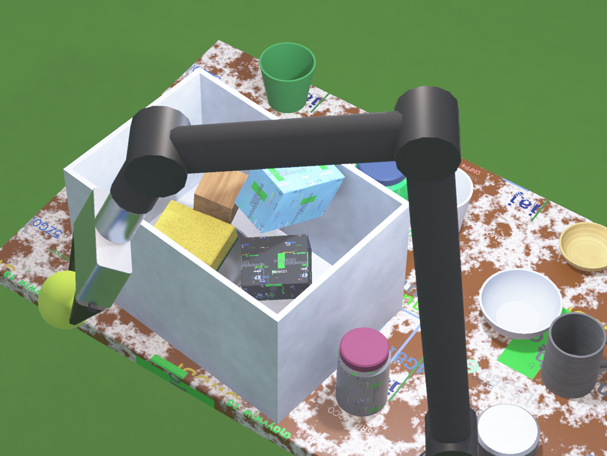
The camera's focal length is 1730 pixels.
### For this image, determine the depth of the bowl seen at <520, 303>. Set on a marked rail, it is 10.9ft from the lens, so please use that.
10.9ft.

